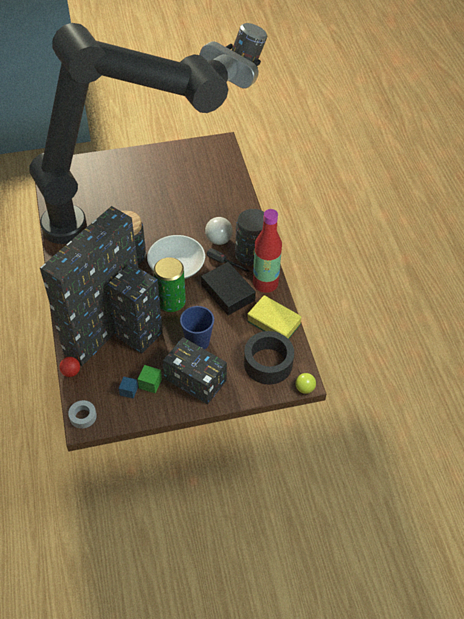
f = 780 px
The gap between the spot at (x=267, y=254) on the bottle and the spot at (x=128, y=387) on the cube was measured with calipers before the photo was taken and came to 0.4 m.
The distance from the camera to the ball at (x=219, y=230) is 1.8 m.
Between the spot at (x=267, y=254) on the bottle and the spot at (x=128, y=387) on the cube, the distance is 0.4 m.
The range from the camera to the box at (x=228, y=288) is 1.7 m.
